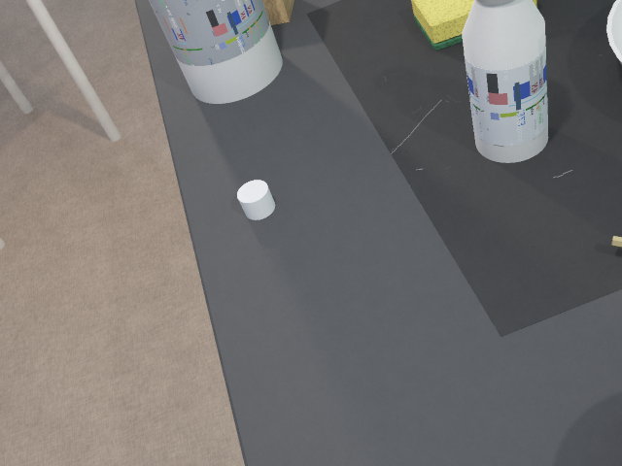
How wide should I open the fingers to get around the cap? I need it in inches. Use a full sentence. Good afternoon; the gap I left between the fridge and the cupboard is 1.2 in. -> For the cap, the width is 0.9 in.
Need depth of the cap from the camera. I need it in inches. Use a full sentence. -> The cap sits 19.2 in from the camera.
